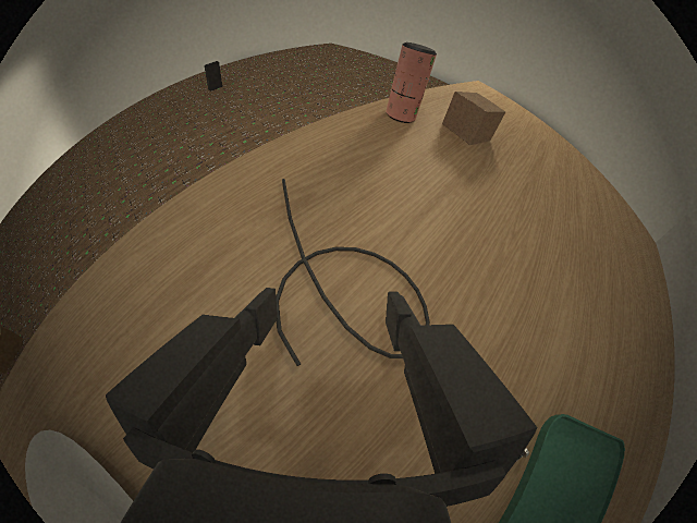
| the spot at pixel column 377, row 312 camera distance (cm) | 20 |
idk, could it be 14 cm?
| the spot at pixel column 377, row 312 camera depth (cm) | 20 |
